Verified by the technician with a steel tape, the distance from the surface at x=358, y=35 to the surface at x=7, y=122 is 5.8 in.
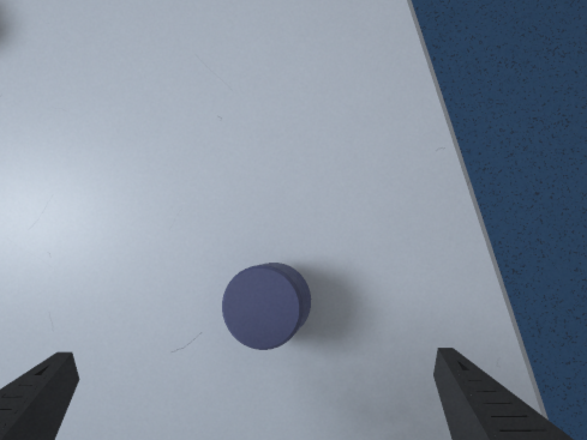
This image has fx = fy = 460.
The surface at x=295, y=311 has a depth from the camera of 5.7 in.
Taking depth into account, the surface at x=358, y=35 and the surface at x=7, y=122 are 5.8 in apart.
